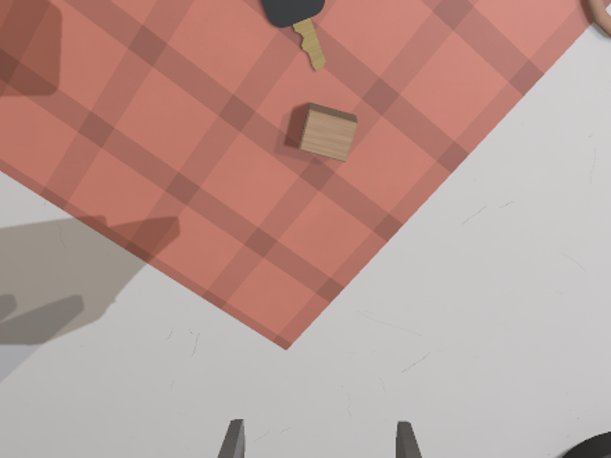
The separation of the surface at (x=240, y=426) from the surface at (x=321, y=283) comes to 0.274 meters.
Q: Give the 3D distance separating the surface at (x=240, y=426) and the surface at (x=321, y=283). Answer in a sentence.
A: The vector from the surface at (x=240, y=426) to the surface at (x=321, y=283) has a length of 0.274 meters.
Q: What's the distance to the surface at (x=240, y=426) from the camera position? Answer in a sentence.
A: The distance from the camera to the surface at (x=240, y=426) is 0.15 meters.
